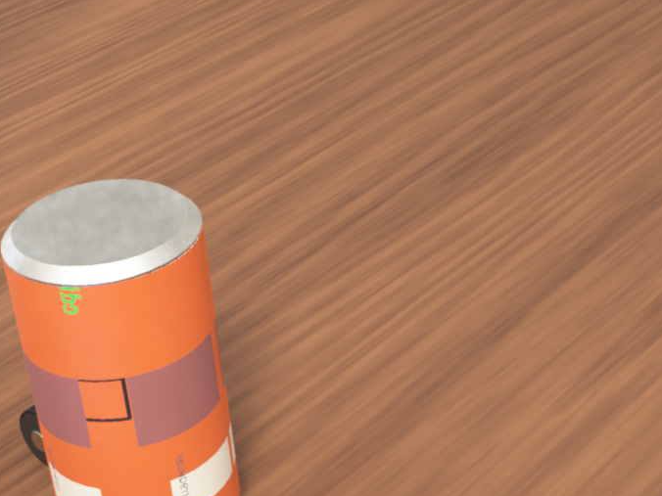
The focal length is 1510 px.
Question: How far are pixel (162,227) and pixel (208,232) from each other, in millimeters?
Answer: Approx. 246 millimetres

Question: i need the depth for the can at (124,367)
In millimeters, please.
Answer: Approx. 482 millimetres

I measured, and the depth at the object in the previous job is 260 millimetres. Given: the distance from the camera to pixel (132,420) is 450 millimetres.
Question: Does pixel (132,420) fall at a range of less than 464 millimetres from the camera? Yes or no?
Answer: Yes

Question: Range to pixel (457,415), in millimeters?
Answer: Approx. 538 millimetres

